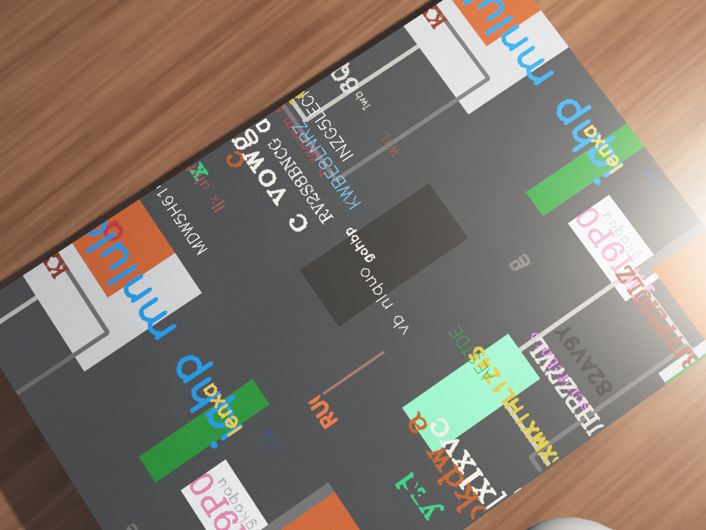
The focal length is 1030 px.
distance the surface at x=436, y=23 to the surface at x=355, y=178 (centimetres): 7
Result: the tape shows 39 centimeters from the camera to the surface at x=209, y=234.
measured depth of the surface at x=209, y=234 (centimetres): 39
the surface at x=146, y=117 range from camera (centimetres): 43
